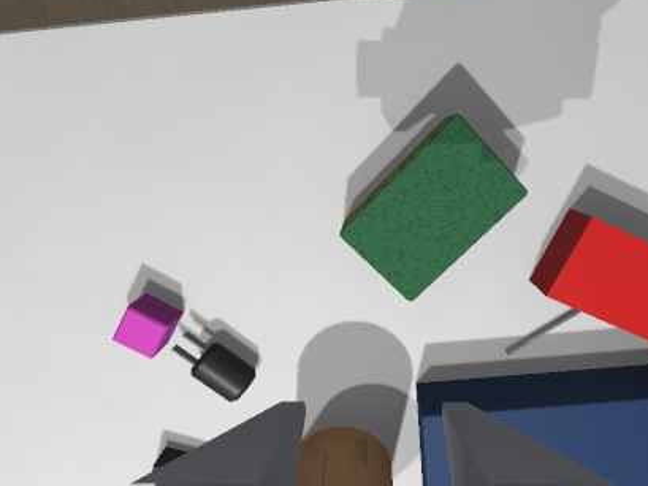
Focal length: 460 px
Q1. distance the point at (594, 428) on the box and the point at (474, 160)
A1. 185 mm

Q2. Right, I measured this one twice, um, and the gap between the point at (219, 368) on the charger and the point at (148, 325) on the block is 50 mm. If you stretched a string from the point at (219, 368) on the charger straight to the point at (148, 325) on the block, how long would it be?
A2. 50 mm

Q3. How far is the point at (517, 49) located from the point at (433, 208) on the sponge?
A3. 103 mm

